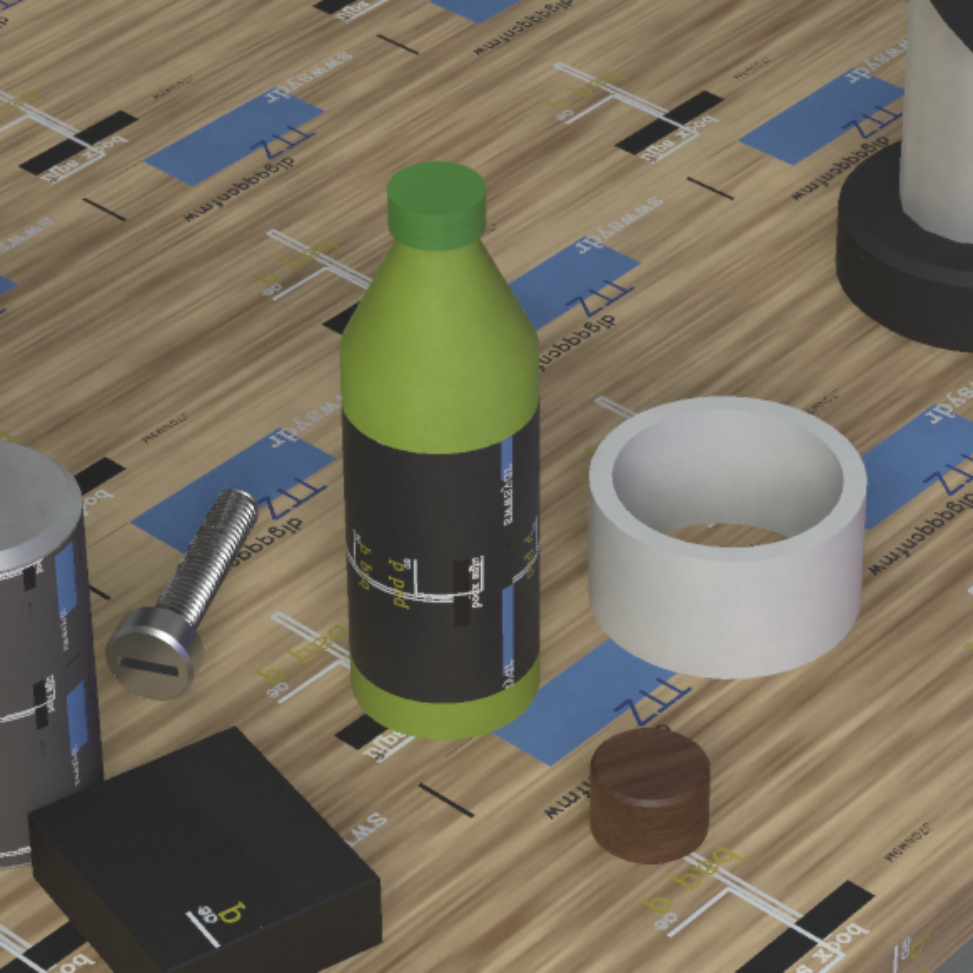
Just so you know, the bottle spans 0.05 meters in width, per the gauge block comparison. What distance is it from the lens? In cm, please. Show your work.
Physical size = 5.0 cm (your figure)
Opposite edges: (342, 451), (537, 449)
Apparent size = sqrt((537 - 342)^2 + (451 - 449)^2) = 195 px
Focal length ≈ 4140 px
Depth = focal length * physical size / apparent size = 4140 * 5.0 / 195 = 106.2 cm
